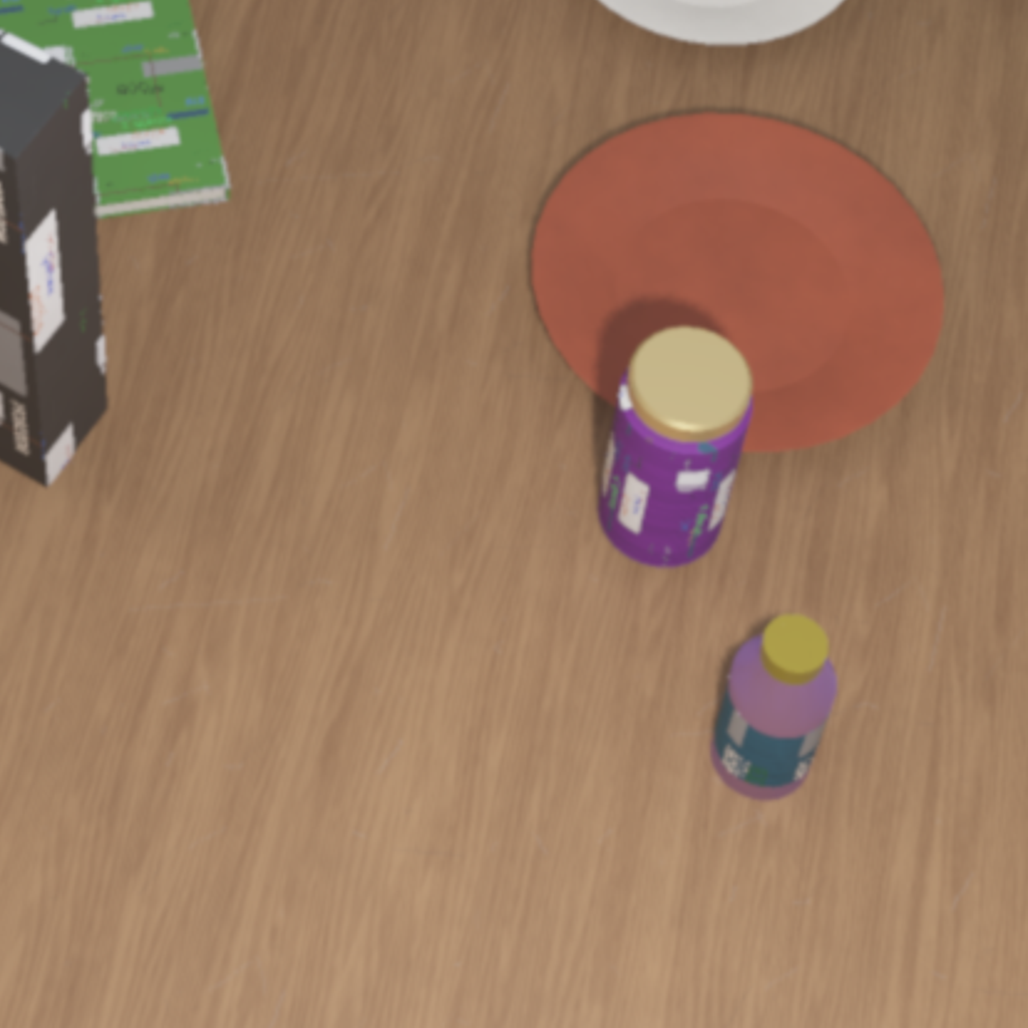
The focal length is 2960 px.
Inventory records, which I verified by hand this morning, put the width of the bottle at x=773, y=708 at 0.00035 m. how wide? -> Roughly 0.05 m. The 0.00035 m figure must have the wrong number or unit.
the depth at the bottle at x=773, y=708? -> Approximately 1.38 m
